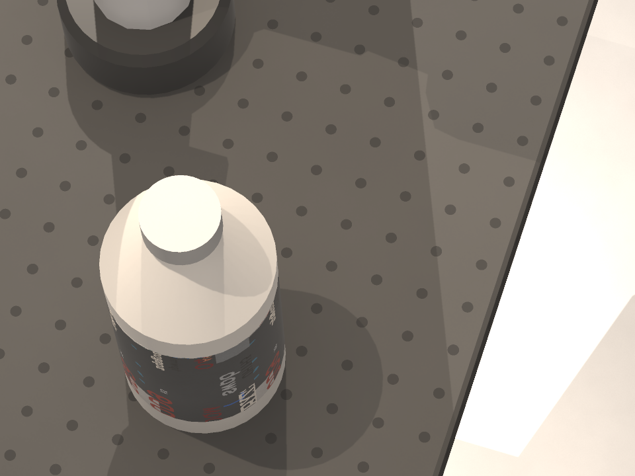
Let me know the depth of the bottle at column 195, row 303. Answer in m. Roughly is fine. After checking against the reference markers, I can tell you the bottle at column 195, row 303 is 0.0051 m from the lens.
0.0051 m can't be right. It looks like about 1.02 m.

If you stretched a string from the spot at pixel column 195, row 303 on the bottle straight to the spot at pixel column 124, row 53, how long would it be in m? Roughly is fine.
0.17 m

